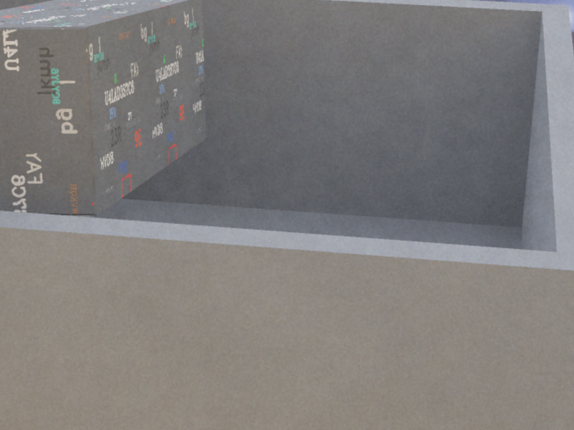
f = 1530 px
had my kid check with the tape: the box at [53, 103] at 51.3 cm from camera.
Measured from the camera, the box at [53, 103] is 51.3 cm away.
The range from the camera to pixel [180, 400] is 50.6 cm.
